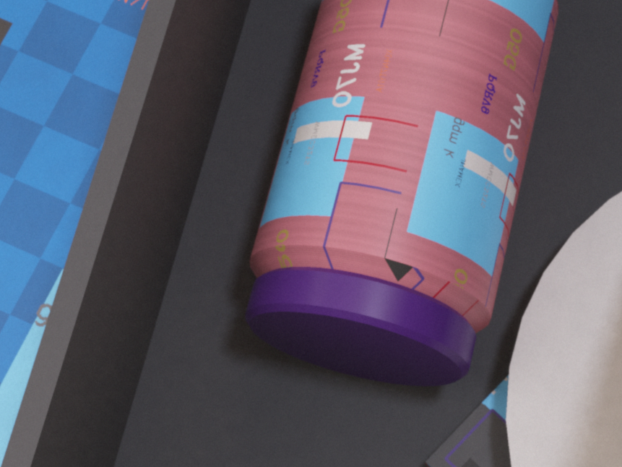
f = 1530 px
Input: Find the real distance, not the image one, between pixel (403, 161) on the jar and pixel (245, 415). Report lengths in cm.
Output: approximately 11.4 cm
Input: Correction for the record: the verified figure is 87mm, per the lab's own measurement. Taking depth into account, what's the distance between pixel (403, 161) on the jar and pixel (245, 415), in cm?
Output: 8.7 cm
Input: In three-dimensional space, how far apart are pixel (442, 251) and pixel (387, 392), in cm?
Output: approximately 6.2 cm
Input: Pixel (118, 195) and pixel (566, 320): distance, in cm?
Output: approximately 12.5 cm
